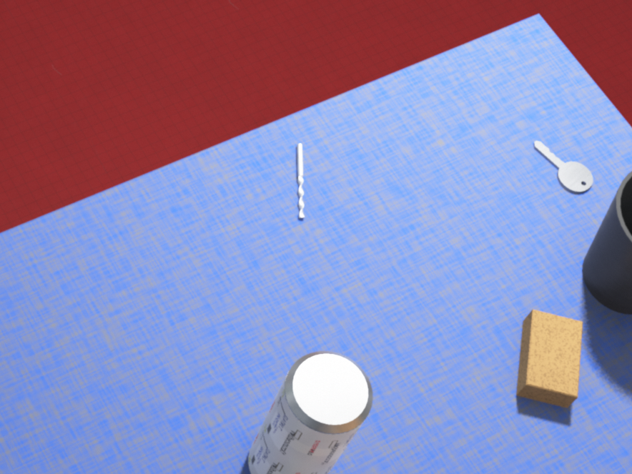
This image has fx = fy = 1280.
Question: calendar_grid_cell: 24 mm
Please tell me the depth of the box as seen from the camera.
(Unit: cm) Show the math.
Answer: Physical size ~ 6.5 cm
Endpoints: (546, 403), (554, 314)
Size in pixels = sqrt((554 - 546)**2 + (403 - 314)**2) = 89 px
Distance from the camera = focal length * physical size / size in pixels = 1280 * 6.5 / 89 = 93.5 cm
